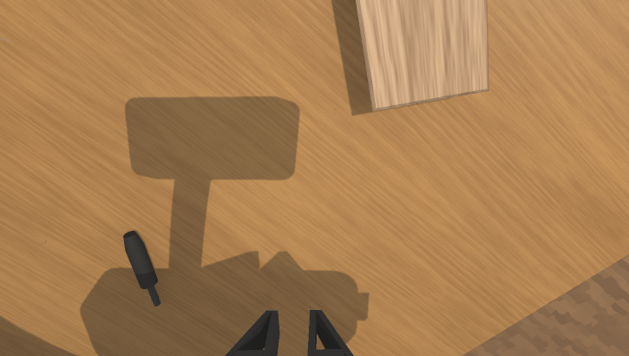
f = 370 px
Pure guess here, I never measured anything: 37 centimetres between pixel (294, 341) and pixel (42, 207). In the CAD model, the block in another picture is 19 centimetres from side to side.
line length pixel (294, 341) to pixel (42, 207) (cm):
14
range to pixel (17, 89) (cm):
15.3
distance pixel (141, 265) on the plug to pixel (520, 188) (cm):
17.2
